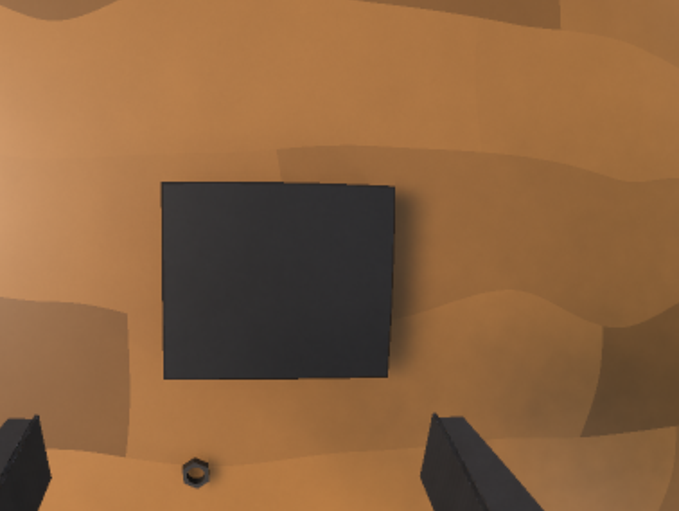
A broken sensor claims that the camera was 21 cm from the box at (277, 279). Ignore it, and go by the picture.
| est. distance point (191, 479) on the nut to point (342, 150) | 13 cm. |
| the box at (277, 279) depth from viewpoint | 18 cm. |
